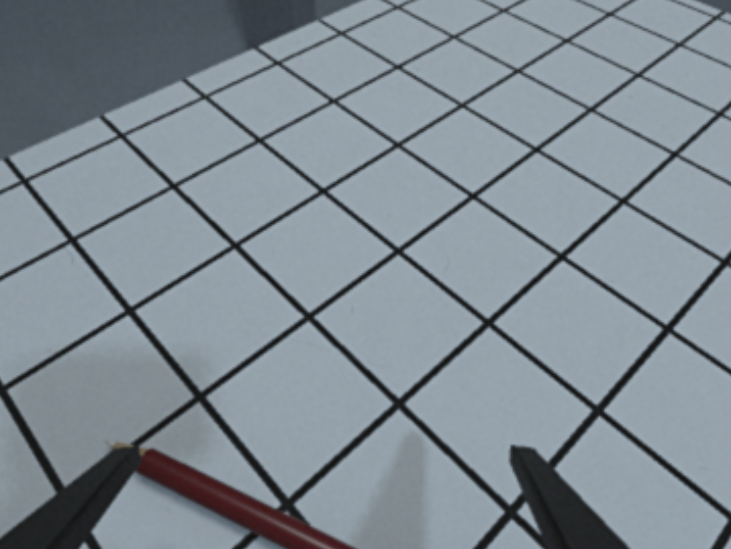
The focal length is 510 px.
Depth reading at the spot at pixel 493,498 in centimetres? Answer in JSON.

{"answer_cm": 13.5}

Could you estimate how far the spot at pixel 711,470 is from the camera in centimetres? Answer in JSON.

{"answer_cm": 14}

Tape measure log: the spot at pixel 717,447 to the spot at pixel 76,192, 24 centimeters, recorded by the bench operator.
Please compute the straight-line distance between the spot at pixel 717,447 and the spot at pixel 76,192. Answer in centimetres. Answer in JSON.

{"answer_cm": 24}

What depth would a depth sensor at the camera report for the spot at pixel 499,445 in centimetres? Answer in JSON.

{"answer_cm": 14.5}

